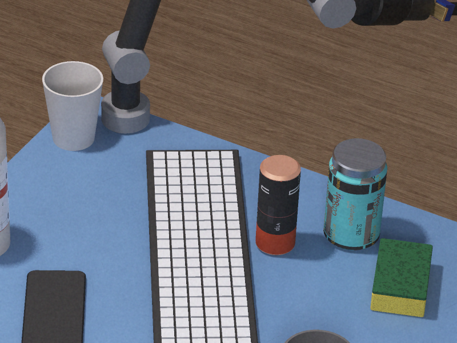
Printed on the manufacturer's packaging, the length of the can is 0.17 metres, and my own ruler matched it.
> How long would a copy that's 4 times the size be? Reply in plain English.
It works out to 0.68 metres.
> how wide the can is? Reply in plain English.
The can has a width of 0.06 metres.
